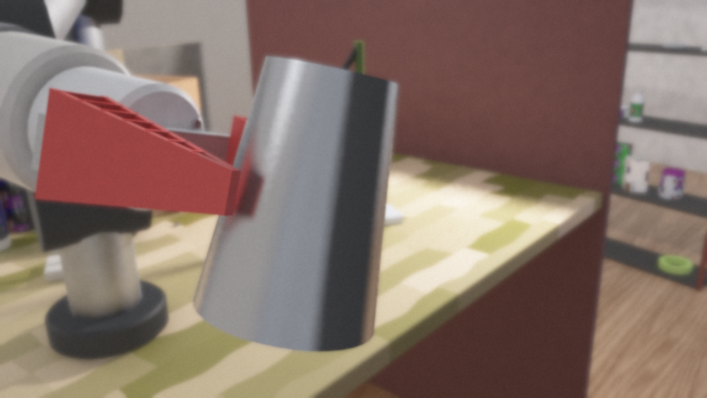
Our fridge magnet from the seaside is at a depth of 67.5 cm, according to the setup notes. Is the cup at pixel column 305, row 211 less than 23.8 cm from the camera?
Yes
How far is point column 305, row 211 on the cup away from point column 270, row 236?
Looks like 1.3 cm.
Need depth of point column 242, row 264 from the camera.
Approximately 19.7 cm.
